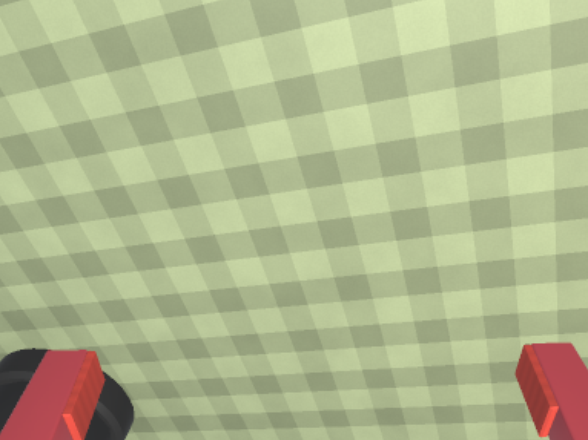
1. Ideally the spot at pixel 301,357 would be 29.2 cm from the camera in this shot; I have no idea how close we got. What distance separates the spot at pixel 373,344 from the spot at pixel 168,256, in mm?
111
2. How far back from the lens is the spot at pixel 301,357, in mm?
300
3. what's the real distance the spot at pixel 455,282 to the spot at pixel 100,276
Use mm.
175
